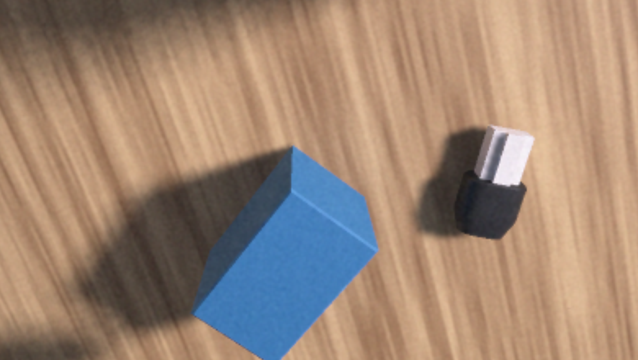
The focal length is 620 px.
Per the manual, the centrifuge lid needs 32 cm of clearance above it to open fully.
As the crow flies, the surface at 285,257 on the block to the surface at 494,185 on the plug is 7 cm.
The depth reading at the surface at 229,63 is 18 cm.
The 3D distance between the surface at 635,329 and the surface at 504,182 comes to 8 cm.
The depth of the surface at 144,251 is 20 cm.
